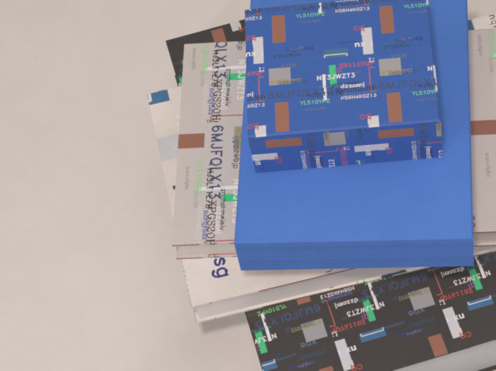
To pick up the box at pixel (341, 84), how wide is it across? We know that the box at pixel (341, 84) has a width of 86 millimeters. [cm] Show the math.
Physical size = 8.6 cm (from the question)
There's nothing to calculate: the width is 8.6 cm.
